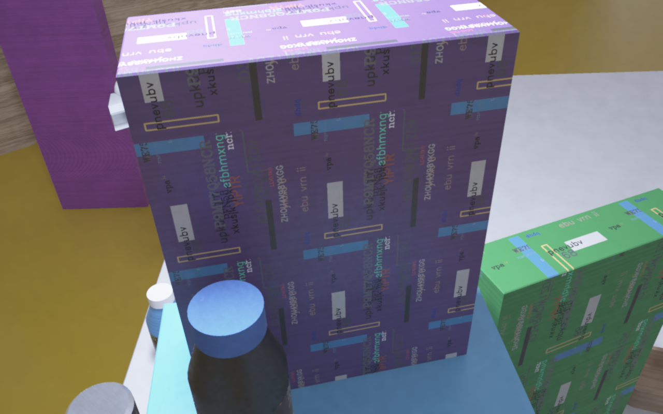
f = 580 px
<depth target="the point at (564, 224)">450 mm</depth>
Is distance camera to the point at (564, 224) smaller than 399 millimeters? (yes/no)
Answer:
No.
